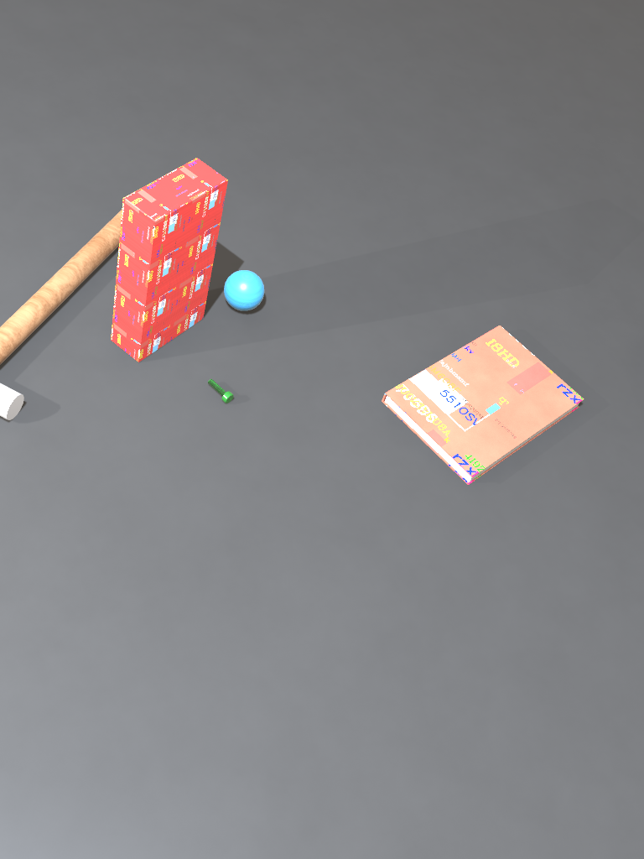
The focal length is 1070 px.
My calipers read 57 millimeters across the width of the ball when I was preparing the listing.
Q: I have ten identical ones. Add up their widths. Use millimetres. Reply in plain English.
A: Going by the figure you gave, it's 570 millimeters.
